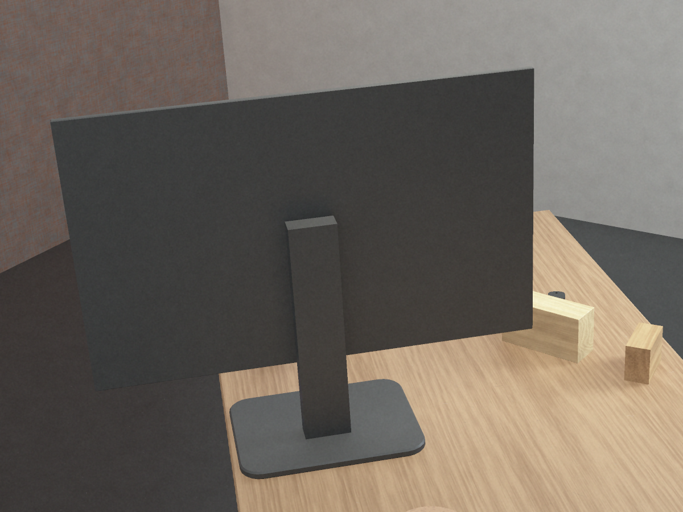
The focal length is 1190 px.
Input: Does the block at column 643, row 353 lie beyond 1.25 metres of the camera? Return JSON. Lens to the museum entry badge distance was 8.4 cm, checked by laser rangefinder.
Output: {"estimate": true}
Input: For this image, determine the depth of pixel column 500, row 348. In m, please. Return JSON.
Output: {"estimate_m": 1.6}
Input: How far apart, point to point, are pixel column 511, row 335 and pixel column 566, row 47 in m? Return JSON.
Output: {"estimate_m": 2.61}
